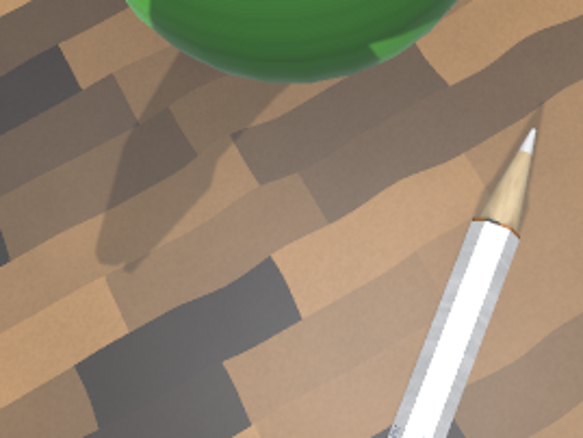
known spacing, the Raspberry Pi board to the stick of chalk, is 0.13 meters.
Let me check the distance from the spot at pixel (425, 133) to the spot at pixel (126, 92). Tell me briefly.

0.057 meters

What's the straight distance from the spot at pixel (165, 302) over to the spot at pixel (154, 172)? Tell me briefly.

That's roughly 0.024 meters.

